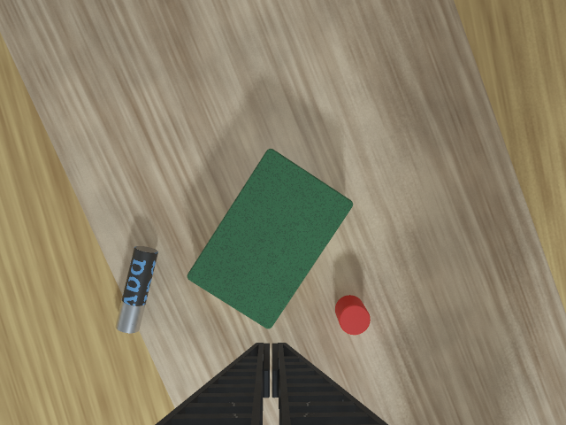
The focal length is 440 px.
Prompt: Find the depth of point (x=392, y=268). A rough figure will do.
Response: Around 35 centimetres.

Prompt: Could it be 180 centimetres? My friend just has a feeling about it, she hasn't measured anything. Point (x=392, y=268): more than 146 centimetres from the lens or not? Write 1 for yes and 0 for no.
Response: 0

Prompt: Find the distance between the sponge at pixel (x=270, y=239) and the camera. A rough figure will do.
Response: Around 31 centimetres.

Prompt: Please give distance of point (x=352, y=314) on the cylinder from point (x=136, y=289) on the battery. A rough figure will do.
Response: Around 16 centimetres.

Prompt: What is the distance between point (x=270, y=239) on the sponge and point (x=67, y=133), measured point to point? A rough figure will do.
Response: Around 18 centimetres.

